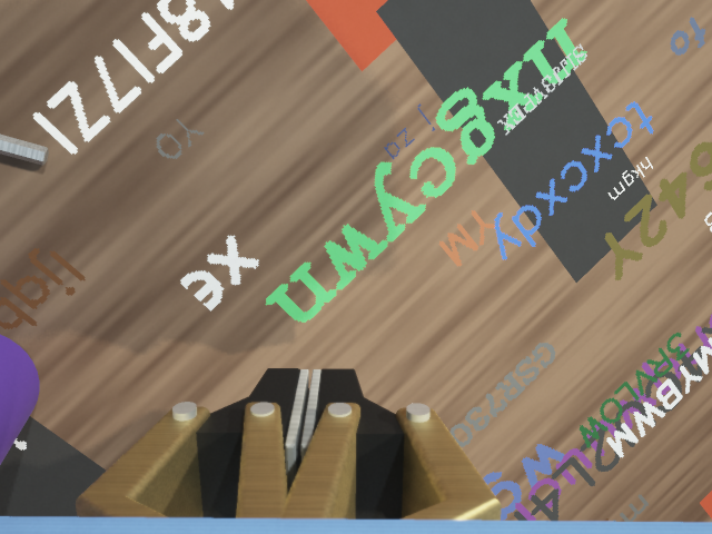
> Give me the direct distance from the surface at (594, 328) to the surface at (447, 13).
Roughly 11.5 centimetres.
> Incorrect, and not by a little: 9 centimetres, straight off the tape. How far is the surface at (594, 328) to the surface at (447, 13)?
According to the information above, 9 centimetres.
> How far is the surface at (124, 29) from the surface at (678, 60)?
I get 12.9 centimetres.
